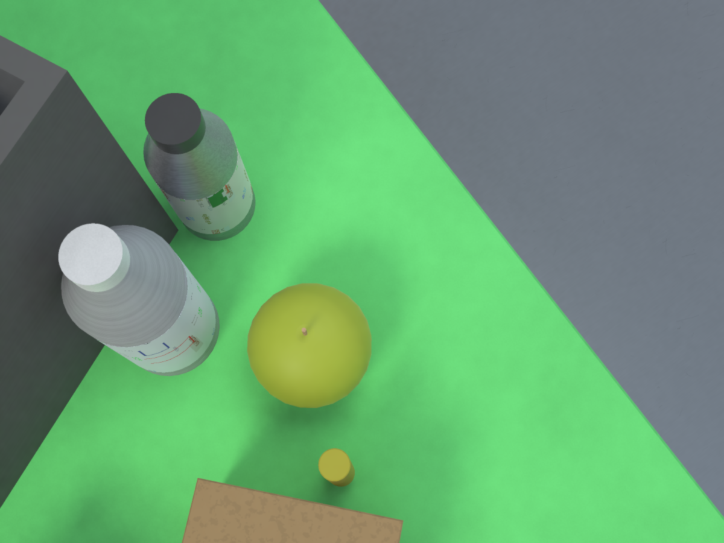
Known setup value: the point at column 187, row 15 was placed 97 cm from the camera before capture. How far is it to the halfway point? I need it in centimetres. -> 48.5 cm
